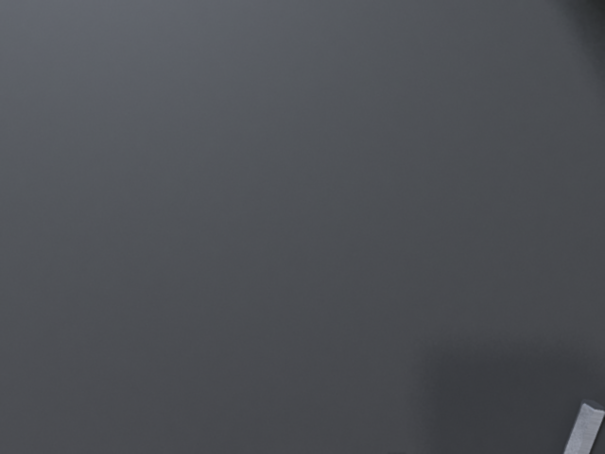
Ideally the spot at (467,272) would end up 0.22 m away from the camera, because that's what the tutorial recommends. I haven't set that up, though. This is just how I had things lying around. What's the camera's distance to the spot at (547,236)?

0.105 m

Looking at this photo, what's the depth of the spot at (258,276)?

0.107 m

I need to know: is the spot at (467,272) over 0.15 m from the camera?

no

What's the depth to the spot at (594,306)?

0.109 m

